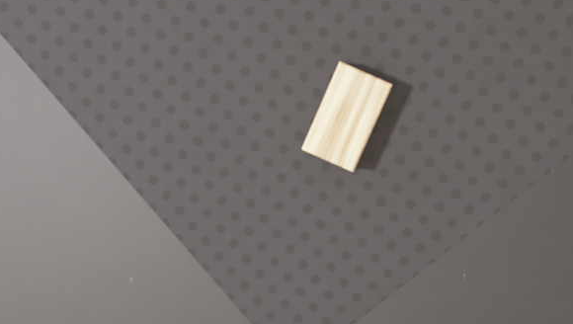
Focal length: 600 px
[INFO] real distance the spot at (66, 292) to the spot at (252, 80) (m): 0.186
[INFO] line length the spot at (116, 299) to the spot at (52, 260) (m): 0.049
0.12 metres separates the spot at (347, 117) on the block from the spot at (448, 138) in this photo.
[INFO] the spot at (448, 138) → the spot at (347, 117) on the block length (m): 0.12
